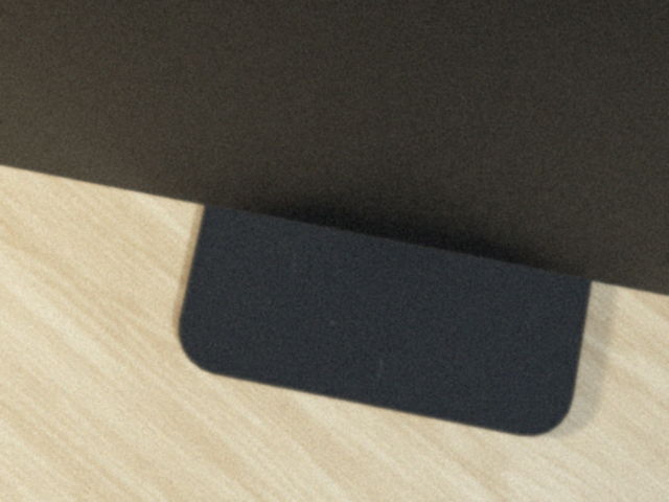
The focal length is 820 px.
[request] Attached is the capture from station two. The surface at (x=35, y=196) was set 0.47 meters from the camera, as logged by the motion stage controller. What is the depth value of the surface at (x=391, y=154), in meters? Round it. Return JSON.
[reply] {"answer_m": 0.22}
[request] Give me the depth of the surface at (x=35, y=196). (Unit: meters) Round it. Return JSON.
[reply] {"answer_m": 0.47}
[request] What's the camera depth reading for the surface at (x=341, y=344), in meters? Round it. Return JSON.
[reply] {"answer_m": 0.45}
